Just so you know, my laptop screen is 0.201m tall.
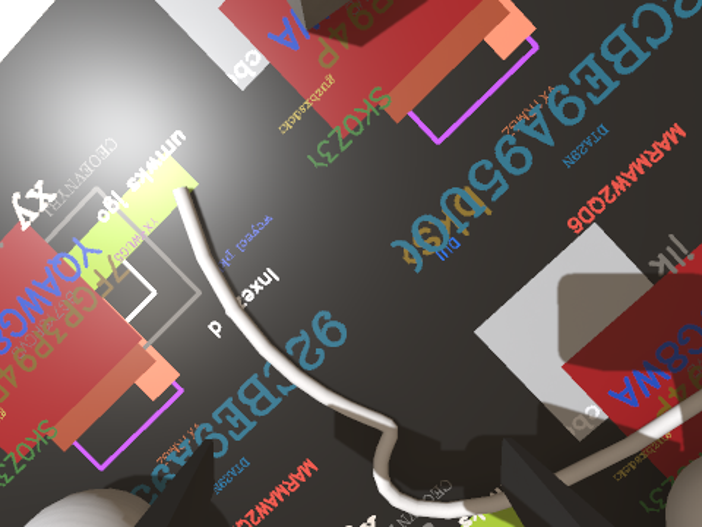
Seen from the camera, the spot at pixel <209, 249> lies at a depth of 0.205m.
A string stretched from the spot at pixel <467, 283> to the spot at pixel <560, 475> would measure 0.092m.
